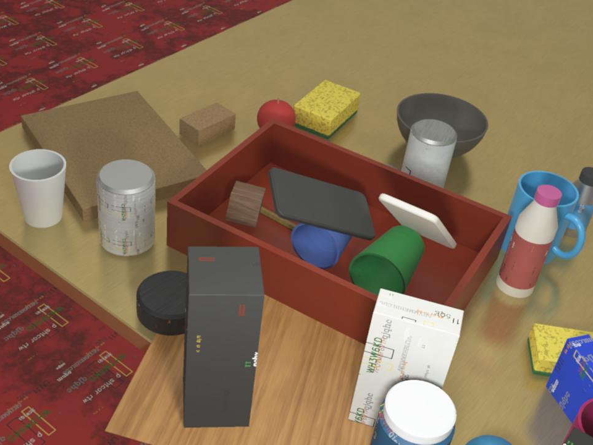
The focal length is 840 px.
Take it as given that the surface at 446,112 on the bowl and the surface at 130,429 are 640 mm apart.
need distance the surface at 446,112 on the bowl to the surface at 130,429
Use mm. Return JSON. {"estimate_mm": 640}
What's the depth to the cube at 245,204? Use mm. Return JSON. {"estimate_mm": 923}
